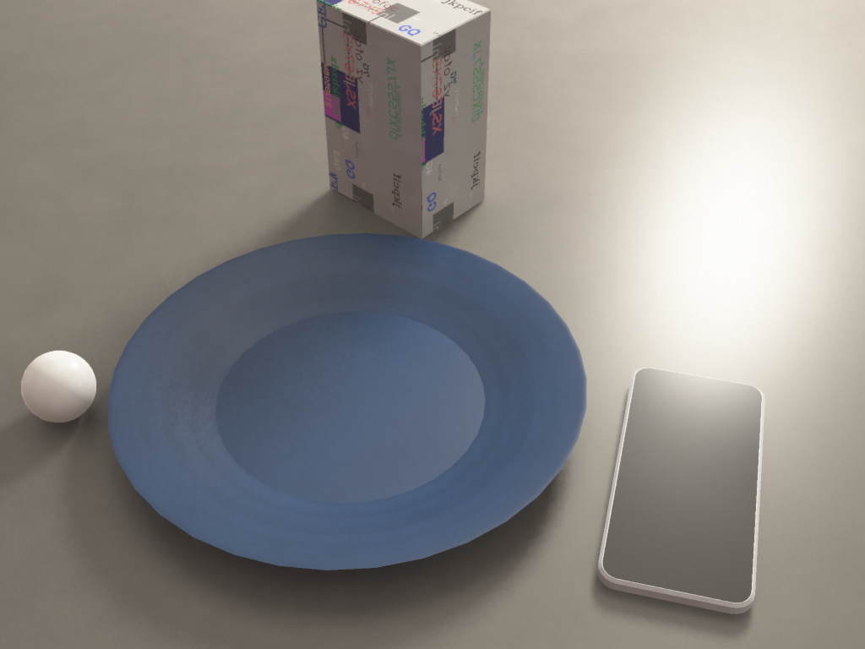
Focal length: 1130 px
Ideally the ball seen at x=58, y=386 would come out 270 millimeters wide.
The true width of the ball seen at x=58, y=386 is 39 millimeters.
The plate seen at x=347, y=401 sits 643 millimeters from the camera.
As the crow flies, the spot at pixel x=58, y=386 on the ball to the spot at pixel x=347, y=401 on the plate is 157 millimeters.
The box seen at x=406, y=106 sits 705 millimeters from the camera.
